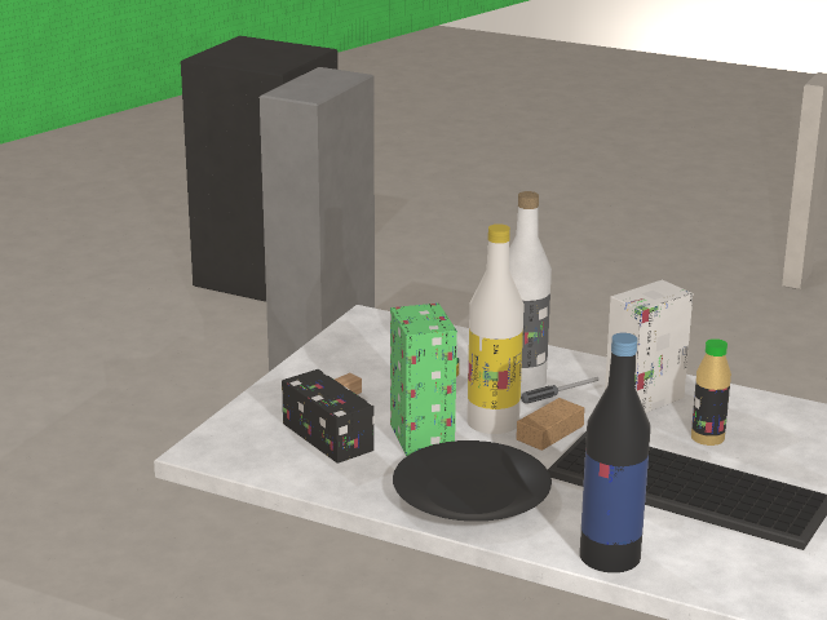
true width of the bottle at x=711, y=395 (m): 0.04
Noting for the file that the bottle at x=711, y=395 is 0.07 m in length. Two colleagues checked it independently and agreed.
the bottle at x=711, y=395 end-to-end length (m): 0.07
